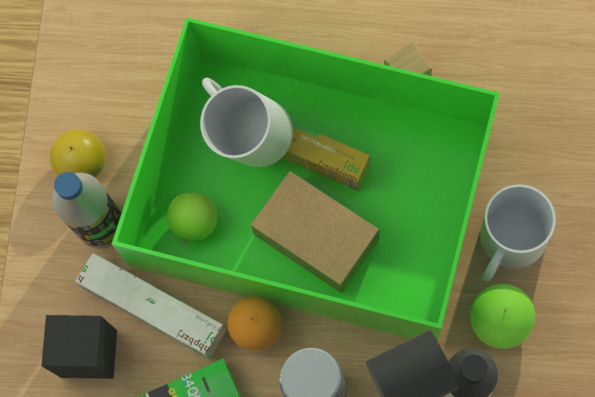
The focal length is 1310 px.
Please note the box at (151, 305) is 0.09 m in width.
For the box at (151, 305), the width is 0.09 m.
